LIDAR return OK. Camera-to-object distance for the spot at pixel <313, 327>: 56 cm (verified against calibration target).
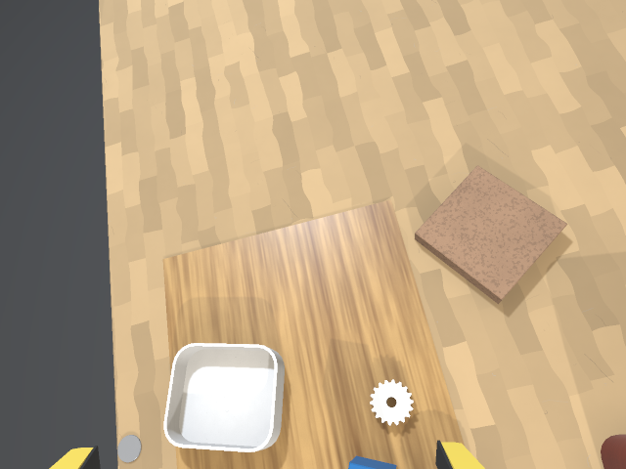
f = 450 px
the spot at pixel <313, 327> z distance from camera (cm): 56
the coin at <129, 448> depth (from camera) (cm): 55
